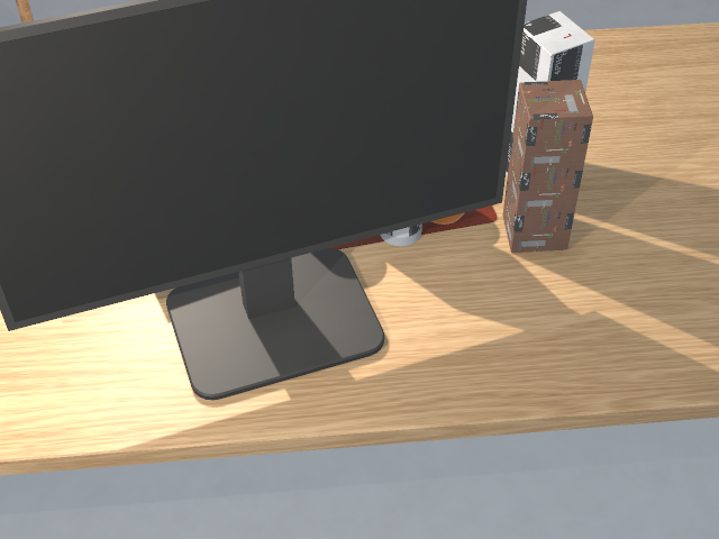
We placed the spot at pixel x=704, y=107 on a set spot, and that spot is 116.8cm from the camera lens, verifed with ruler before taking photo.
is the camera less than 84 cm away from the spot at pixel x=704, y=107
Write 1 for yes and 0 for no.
0

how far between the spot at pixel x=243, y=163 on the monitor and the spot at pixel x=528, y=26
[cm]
Roughly 32.5 cm

